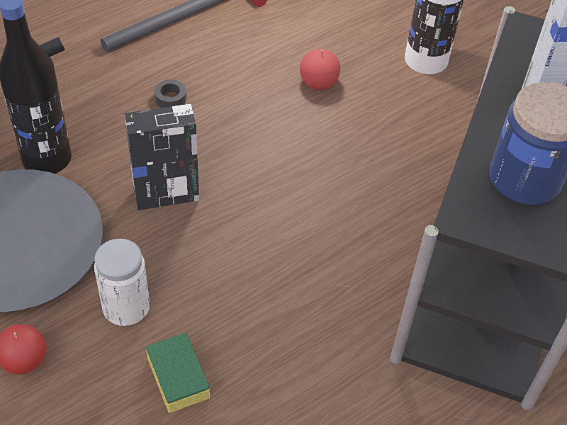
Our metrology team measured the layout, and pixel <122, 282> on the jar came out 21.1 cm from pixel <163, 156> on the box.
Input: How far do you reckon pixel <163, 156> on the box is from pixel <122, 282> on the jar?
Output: 21.1 cm
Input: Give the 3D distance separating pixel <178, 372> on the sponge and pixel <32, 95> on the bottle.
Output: Roughly 43.4 cm
